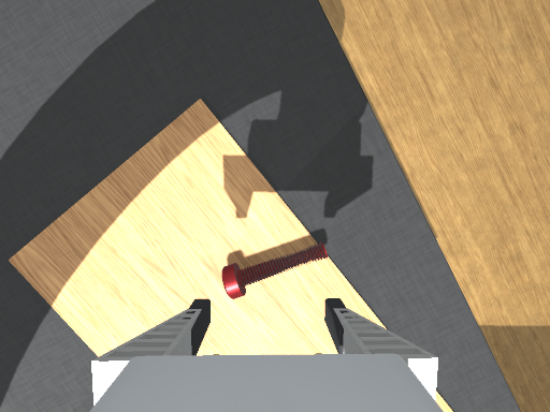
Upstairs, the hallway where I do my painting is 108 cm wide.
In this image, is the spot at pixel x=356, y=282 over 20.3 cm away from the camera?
yes
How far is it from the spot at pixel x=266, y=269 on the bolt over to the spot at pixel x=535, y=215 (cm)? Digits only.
138.6
